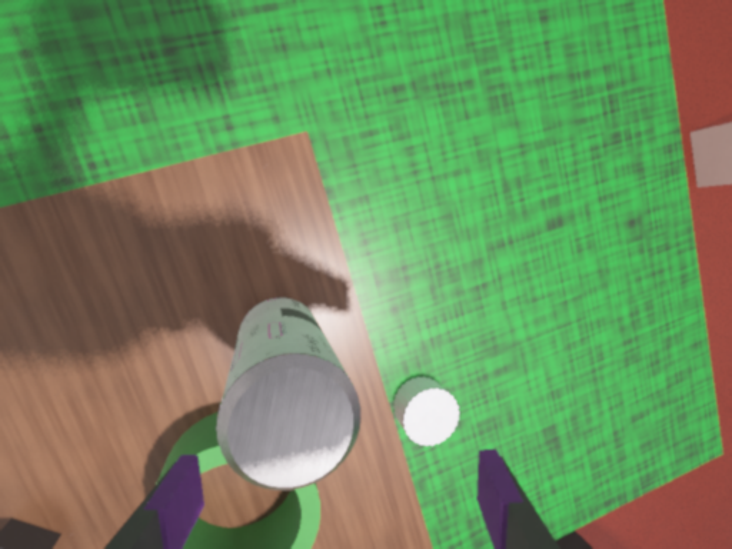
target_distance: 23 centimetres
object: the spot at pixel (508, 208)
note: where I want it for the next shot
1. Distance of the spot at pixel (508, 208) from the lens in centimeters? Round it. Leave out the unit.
31
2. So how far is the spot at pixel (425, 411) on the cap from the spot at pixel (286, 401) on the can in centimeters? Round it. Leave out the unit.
16
